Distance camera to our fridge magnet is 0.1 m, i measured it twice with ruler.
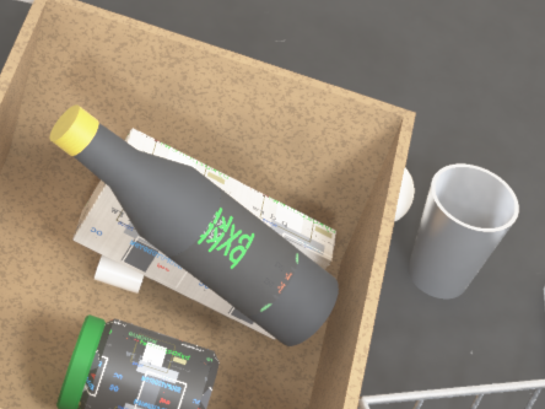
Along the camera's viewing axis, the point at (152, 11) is 1.8 m out.
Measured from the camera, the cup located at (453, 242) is 1.6 m away.
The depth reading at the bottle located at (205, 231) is 1.4 m.
